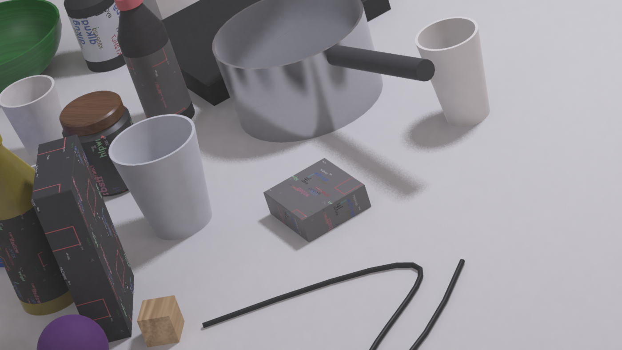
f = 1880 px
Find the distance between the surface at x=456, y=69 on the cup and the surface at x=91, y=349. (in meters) About 0.47 m
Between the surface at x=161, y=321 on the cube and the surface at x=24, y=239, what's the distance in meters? About 0.17 m
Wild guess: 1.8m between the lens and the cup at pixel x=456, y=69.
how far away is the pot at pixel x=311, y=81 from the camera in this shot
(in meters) About 1.97 m
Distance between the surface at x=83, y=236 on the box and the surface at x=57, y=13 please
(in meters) About 0.63 m
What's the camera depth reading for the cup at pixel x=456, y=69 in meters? About 1.9 m
